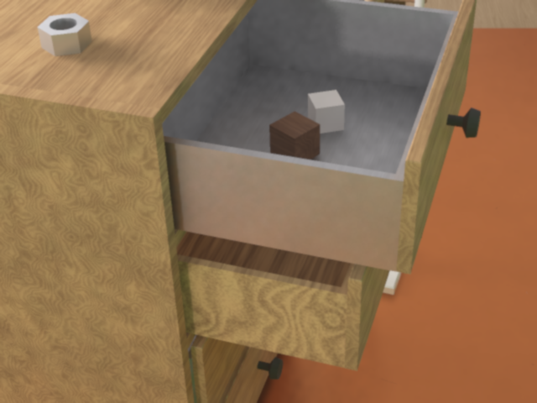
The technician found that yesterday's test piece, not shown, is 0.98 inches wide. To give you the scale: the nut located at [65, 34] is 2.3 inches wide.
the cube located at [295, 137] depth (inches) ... 44.4
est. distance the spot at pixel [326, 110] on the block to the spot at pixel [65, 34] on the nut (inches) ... 14.2
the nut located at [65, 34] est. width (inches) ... 2.3
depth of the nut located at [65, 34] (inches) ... 40.9
